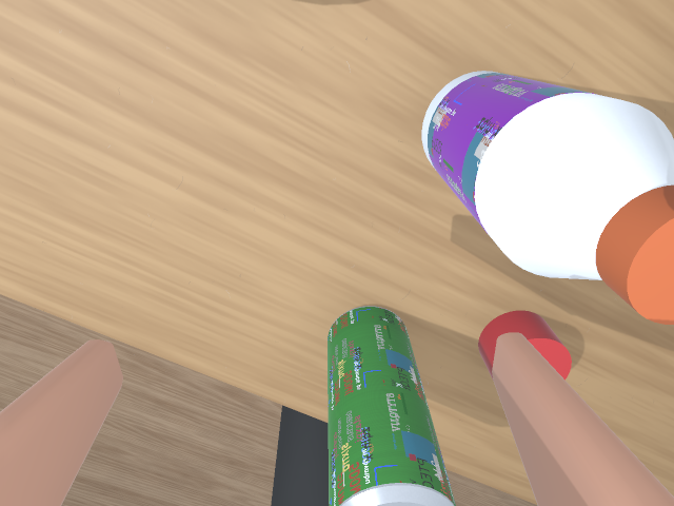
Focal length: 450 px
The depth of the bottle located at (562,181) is 122 mm.
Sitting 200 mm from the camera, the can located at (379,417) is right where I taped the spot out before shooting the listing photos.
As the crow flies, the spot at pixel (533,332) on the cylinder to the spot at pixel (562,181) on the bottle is 173 mm.
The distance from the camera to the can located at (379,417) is 200 mm.
